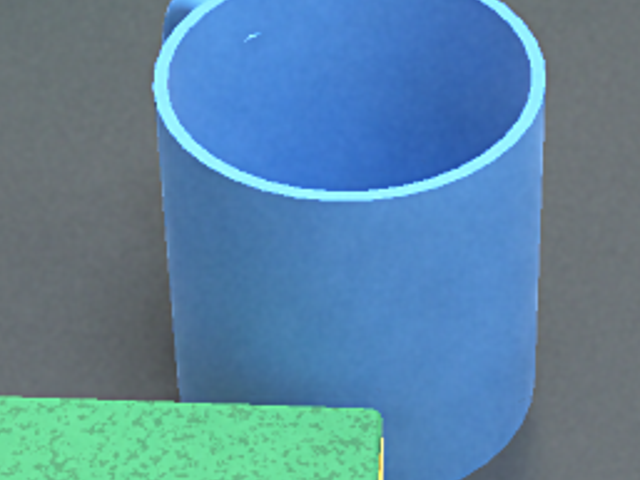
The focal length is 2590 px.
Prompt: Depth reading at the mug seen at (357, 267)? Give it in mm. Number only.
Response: 562

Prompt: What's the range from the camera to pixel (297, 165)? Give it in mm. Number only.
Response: 651

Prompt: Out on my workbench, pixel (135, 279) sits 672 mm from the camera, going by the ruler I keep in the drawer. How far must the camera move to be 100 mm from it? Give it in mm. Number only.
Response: 572

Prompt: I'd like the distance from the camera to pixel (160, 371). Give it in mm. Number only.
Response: 646

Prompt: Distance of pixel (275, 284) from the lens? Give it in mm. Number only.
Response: 570

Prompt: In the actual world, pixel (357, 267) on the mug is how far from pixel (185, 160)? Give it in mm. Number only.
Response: 44

